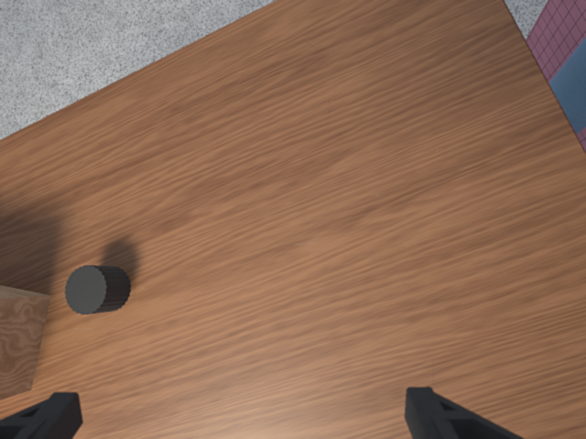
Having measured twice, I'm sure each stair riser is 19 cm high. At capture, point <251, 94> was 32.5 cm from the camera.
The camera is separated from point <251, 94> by 32.5 cm.
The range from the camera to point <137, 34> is 136 cm.
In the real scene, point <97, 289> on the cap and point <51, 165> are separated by 13.7 cm, point to point.
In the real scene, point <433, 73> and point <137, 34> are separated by 133.9 cm, point to point.
